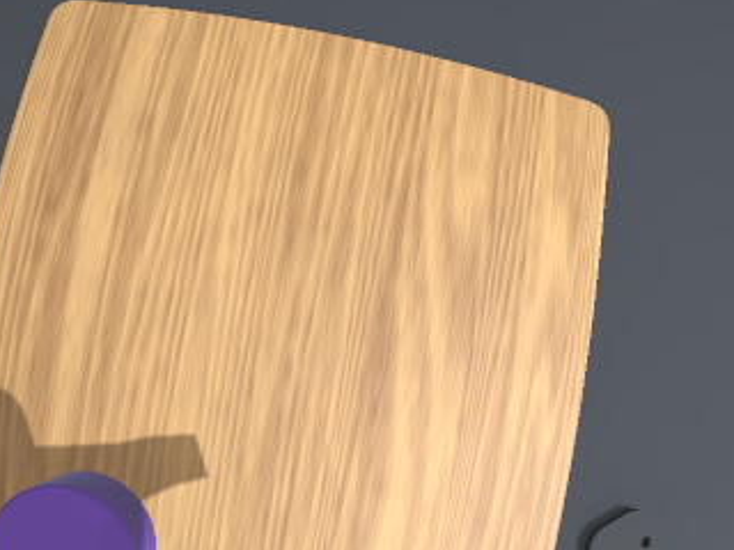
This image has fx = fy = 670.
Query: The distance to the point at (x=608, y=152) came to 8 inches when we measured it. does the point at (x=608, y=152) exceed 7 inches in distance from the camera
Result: yes
